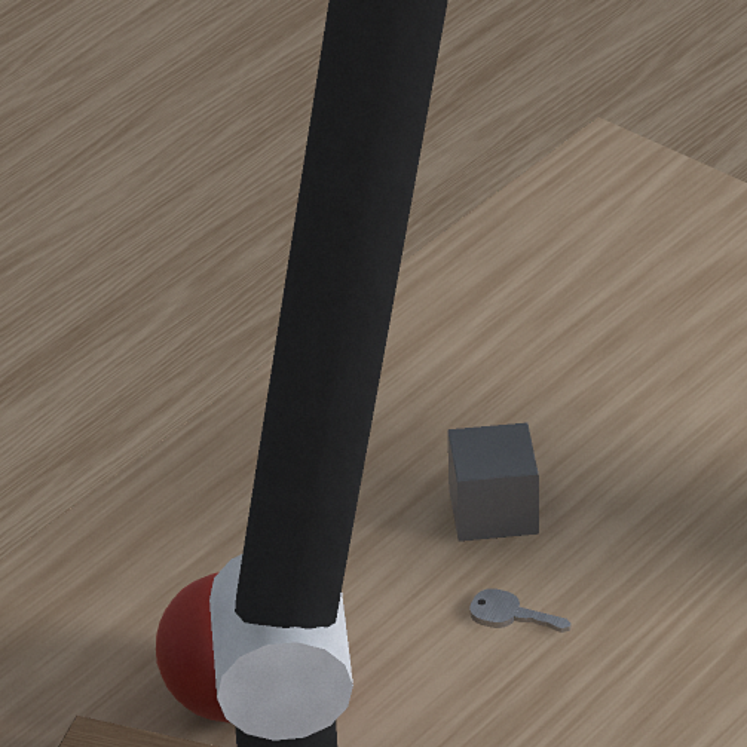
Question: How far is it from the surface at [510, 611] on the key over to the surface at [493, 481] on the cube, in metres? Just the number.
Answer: 0.06

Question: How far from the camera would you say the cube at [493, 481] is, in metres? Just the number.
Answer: 1.67

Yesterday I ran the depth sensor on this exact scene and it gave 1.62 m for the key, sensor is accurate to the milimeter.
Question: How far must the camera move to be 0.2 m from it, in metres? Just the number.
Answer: 1.42

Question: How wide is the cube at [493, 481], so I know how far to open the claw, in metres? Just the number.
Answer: 0.04

